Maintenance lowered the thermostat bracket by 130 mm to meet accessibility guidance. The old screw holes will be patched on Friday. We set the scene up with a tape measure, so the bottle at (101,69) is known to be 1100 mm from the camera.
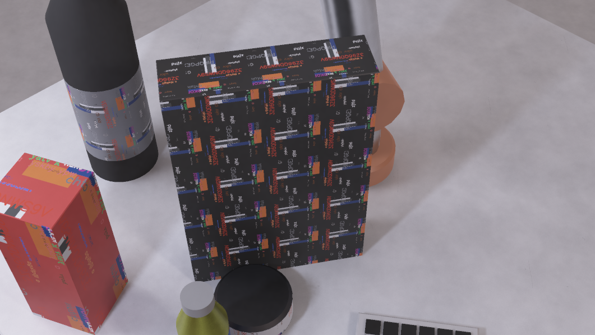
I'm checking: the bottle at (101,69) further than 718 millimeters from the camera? yes
